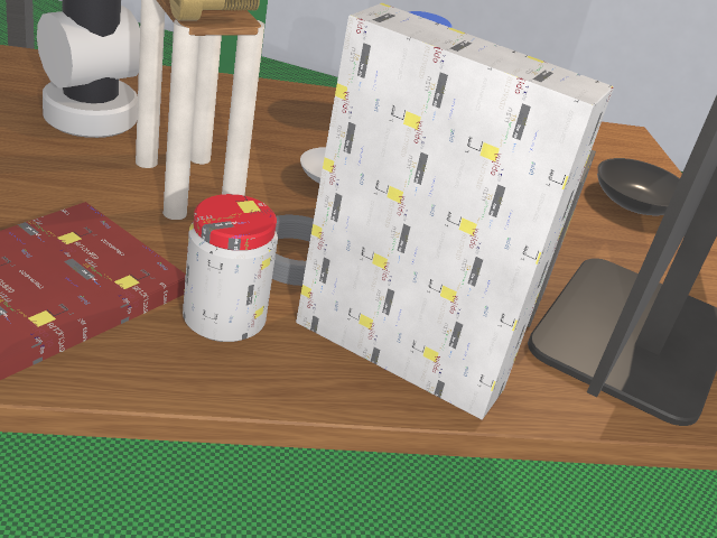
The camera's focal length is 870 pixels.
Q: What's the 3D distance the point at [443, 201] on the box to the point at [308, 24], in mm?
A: Around 2849 millimeters, point to point.
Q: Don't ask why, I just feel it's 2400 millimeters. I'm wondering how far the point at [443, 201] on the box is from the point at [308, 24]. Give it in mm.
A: Estimated: 2849 millimeters.
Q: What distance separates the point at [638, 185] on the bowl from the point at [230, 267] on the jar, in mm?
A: It comes to 672 millimeters.
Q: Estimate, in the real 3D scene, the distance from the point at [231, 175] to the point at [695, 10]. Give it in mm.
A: Estimated: 2554 millimeters.
